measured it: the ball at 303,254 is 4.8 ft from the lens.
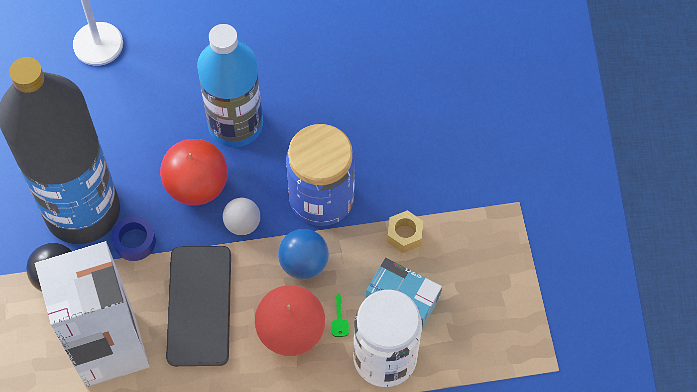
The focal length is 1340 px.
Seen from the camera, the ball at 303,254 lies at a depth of 4.8 ft.
